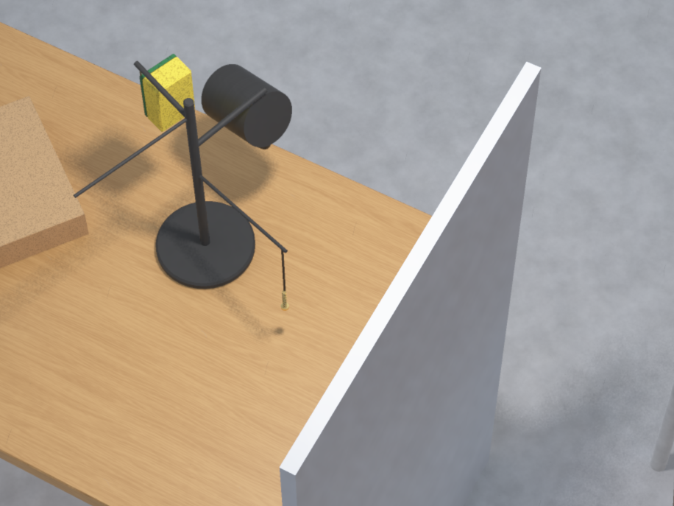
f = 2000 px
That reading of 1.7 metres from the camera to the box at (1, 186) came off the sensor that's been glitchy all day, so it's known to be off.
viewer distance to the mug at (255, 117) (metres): 2.7
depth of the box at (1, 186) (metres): 2.8
